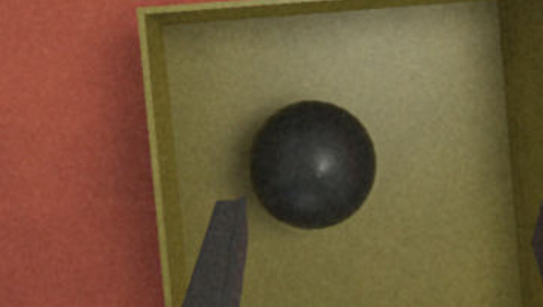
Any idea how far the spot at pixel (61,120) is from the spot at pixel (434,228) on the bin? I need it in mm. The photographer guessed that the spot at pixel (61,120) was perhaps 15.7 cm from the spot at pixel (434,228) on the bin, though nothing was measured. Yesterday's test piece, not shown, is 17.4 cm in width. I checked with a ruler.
around 184 millimetres
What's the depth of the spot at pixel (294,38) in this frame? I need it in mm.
around 339 millimetres
